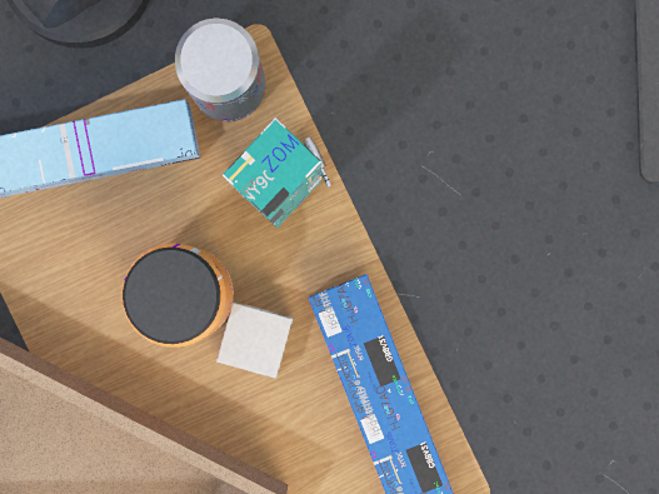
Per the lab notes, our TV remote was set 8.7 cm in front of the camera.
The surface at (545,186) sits 116 cm from the camera.
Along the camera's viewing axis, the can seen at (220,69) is 102.6 cm out.
